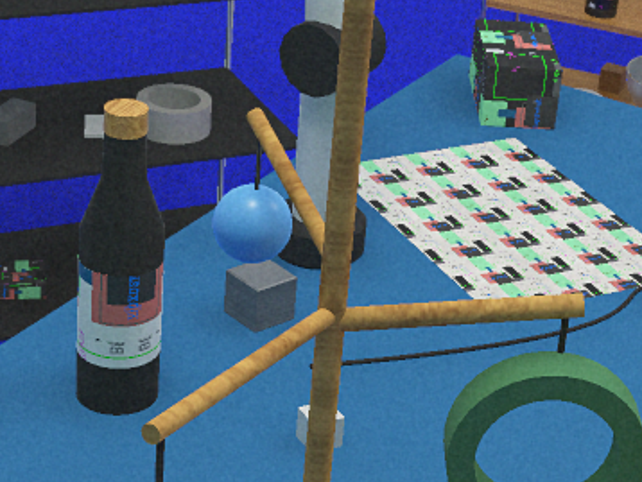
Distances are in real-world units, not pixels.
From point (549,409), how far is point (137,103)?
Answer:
about 393 mm
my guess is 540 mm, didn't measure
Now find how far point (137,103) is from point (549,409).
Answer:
about 393 mm
